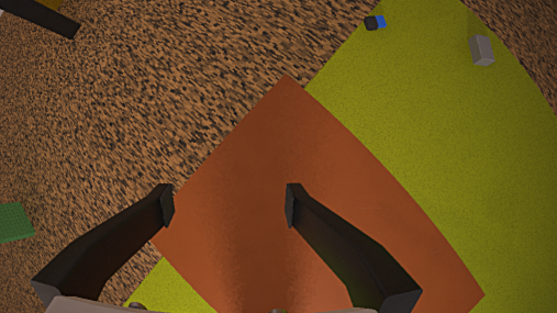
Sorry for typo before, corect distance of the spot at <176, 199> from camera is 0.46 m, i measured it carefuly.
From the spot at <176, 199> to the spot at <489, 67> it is 0.689 m.
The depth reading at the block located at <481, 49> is 0.365 m.
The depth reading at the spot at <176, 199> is 0.46 m.
